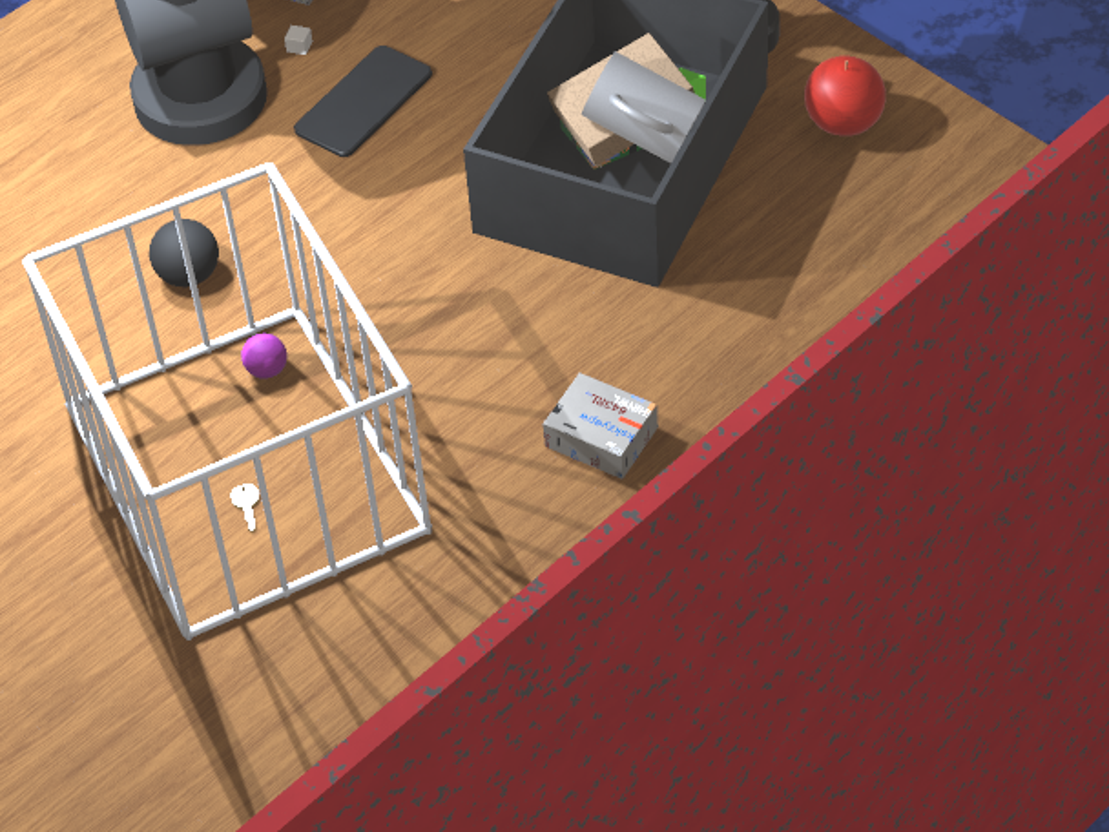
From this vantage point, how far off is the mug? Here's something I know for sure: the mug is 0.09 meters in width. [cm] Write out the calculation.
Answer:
Real span = 9.0 cm (your figure)
Edges: (626, 137), (659, 76)
Apparent span = √((659 − 626)² + (137 − 76)²) = 69 px
Focal length ≈ 2680 px
Distance = focal length × real span / apparent span = 2680 × 9.0 / 69 = 349.6 cm
